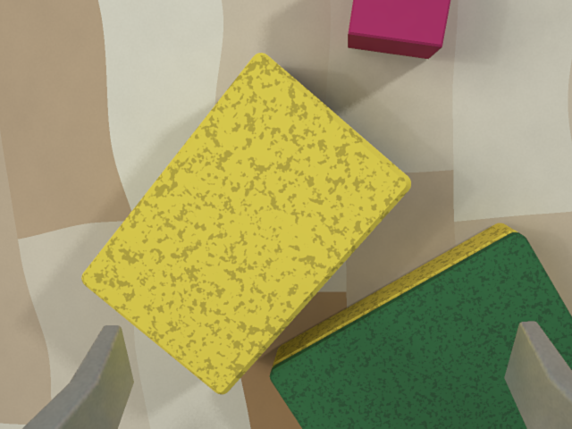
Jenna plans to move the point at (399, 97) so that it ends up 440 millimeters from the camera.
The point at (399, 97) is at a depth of 211 millimeters.
